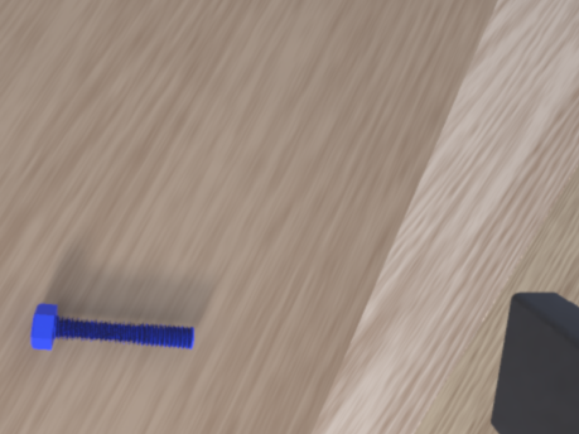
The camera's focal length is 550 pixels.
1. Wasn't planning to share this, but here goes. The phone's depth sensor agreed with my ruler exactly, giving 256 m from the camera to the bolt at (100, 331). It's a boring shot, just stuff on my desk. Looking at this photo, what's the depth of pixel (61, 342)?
261mm
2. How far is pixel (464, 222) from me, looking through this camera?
351mm
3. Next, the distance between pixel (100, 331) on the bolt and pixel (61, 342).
24mm
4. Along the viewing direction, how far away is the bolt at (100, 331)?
I think there's been a mix-up: it looks like 256mm, not 256 m.
